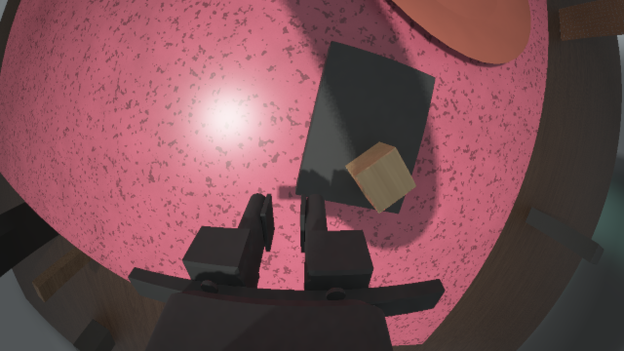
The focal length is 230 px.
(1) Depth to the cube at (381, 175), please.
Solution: 128 millimetres
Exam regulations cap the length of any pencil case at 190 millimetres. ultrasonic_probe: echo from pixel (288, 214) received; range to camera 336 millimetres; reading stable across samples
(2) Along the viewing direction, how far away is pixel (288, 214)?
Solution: 336 millimetres
